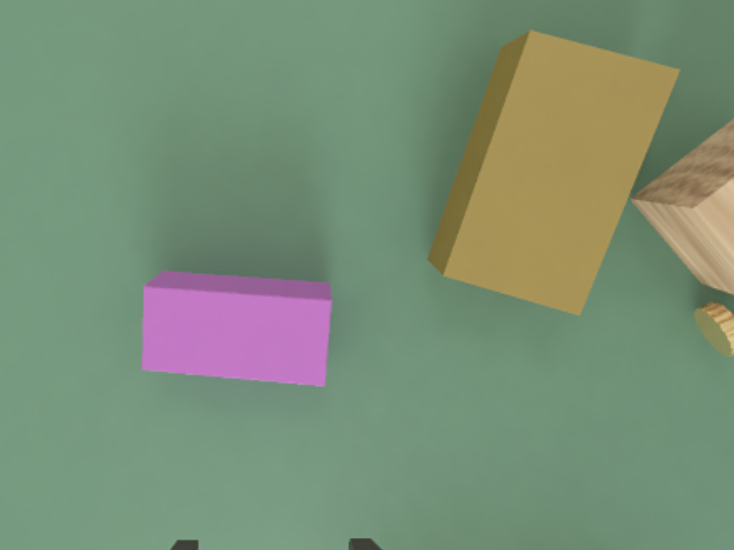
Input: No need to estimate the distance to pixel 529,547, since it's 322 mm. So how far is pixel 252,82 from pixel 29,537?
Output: It comes to 249 mm.
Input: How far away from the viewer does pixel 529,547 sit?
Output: The answer is 322 mm.
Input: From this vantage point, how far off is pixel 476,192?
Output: The camera is 251 mm from pixel 476,192.
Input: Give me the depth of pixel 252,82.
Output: That's 274 mm.
